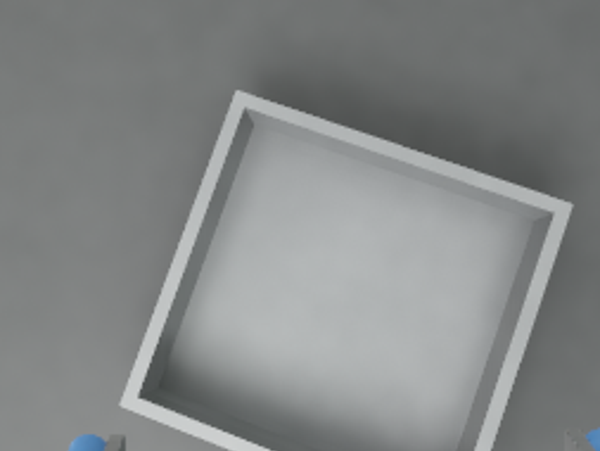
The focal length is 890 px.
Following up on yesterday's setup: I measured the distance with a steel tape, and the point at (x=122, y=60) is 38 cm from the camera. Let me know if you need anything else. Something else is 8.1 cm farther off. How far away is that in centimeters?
46.1 cm
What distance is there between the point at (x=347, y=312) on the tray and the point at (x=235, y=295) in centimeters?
4.6 cm
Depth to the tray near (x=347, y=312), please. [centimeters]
36.4 cm
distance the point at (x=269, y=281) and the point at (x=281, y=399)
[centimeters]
4.8 cm
